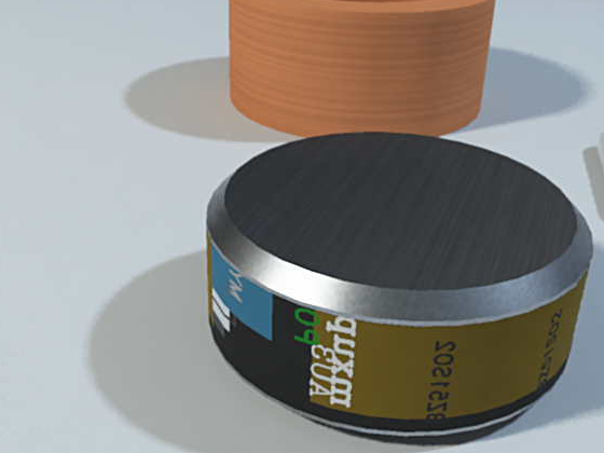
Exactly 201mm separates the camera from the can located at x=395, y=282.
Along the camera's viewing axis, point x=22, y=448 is 213mm out.
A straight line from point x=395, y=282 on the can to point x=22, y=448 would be 107mm long.
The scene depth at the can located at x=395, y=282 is 201mm.
